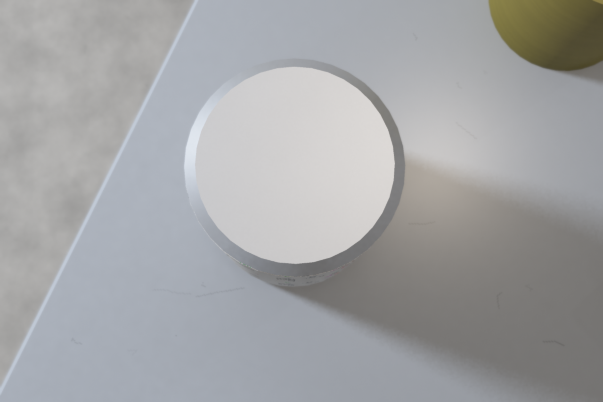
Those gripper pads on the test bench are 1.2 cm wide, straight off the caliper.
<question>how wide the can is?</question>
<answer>7.3 cm</answer>
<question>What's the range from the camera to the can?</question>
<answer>30.7 cm</answer>
